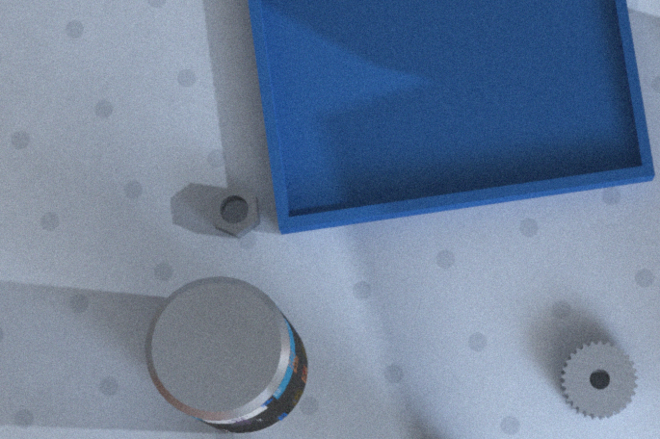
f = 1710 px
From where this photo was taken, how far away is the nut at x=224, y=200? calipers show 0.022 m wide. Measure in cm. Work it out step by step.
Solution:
Real size ≈ 2.2 cm (as stated)
Edges: (215, 226), (256, 196)
Apparent size = √((256 - 215)² + (226 - 196)²) = 51 px
Distance = focal length × real size / apparent size = 1710 × 2.2 / 51 = 73.8 cm
